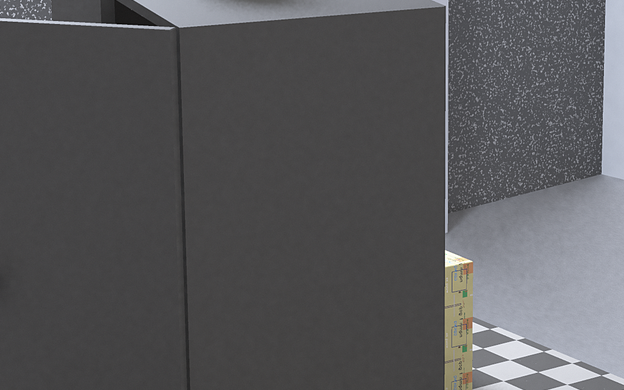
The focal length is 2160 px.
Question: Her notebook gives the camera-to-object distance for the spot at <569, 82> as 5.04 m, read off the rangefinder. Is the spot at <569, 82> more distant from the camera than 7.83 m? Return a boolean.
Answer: false

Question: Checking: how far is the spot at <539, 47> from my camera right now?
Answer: 4.95 m

